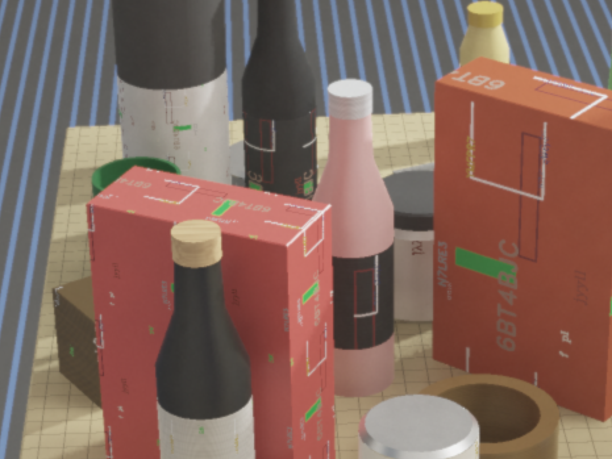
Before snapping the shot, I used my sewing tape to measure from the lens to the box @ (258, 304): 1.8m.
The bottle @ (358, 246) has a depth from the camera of 2.01m.
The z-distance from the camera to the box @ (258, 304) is 1.8m.
